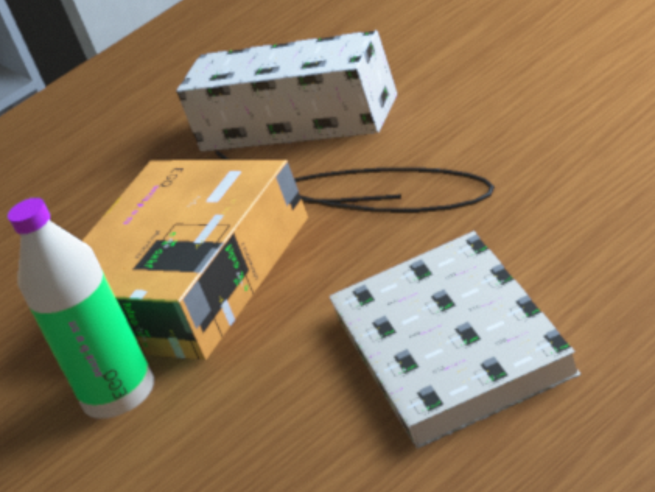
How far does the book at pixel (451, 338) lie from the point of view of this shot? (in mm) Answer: about 1141 millimeters
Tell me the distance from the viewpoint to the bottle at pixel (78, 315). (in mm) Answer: about 1172 millimeters
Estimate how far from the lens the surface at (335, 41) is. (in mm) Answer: about 1494 millimeters
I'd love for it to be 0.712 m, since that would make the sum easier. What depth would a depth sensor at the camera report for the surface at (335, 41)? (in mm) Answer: about 1494 millimeters
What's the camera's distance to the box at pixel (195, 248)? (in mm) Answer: about 1277 millimeters
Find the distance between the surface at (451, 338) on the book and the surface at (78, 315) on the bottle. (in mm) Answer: about 294 millimeters
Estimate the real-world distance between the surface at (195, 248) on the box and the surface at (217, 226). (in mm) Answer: about 32 millimeters
